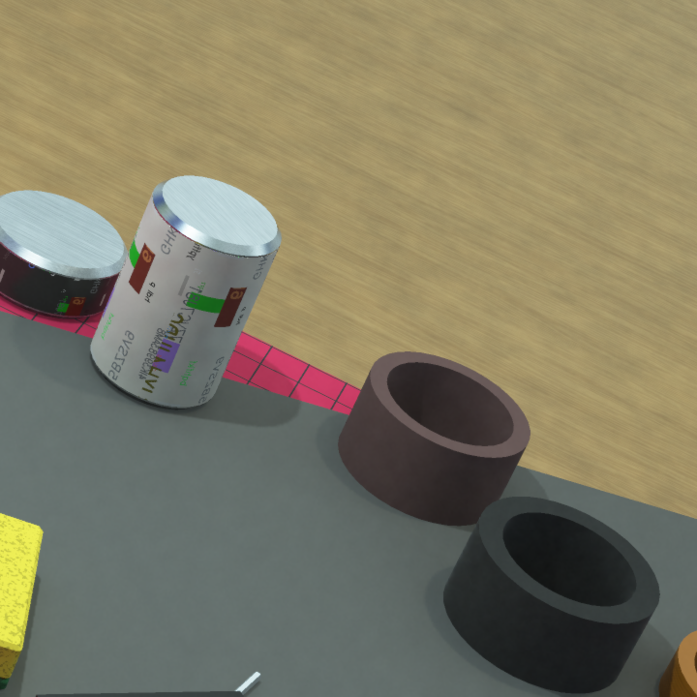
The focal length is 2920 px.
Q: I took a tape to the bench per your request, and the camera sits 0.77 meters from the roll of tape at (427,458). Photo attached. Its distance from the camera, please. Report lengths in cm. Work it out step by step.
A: Depth ≈ 77.0 cm, as given
So the depth is 77.0 cm.
